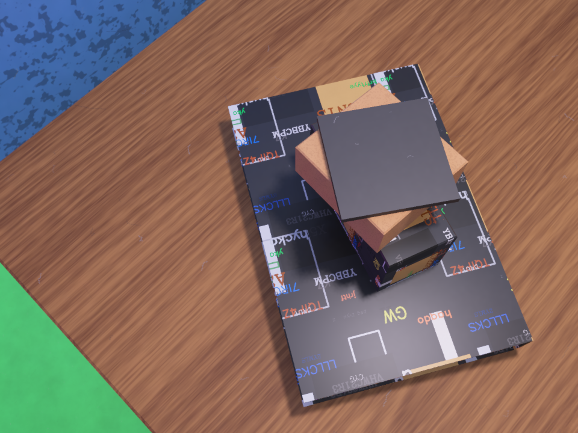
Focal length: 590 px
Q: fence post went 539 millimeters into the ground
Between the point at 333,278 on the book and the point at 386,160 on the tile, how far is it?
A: 90 millimeters
